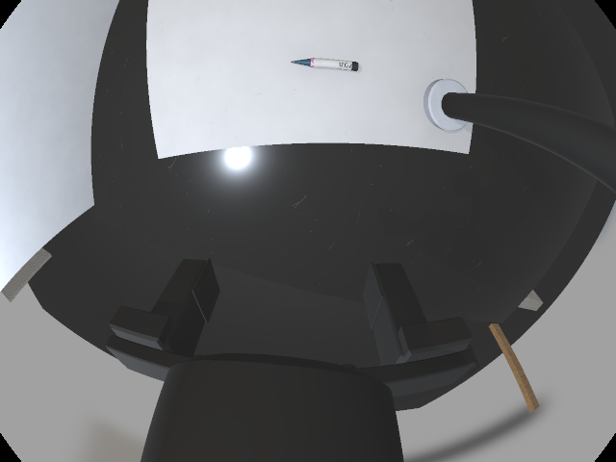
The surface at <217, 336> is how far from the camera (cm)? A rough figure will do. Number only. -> 192
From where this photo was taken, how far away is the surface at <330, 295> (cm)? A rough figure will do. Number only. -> 51
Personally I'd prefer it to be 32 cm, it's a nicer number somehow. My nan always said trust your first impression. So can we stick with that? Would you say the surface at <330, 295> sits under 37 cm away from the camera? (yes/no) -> no
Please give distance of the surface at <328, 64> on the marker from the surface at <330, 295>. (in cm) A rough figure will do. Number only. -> 46
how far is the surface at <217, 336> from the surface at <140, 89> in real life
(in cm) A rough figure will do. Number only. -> 215
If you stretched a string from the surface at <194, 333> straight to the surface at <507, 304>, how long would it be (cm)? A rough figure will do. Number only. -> 97
